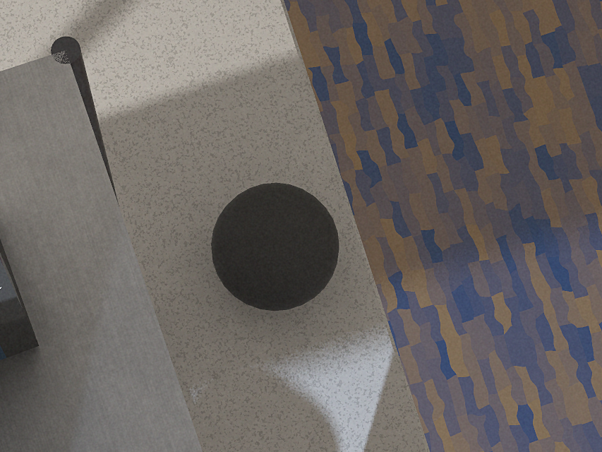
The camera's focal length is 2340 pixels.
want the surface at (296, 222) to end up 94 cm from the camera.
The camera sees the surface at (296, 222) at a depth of 119 cm.
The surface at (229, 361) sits 123 cm from the camera.
